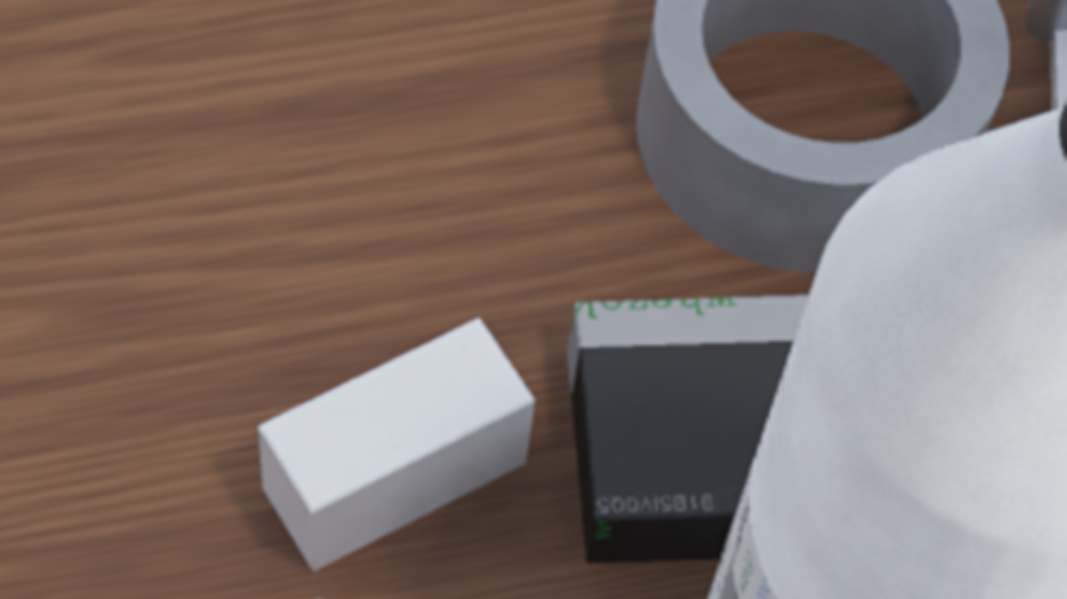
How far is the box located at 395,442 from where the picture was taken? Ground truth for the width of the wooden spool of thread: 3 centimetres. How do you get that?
Physical size ≈ 7.7 cm
Opposite edges: (275, 504), (520, 379)
Size in the image = √((520 - 275)² + (504 - 379)²) = 275 px
Focal length ≈ 2400 px
Depth = focal length × physical size / size in the image = 2400 × 7.7 / 275 = 67.2 cm
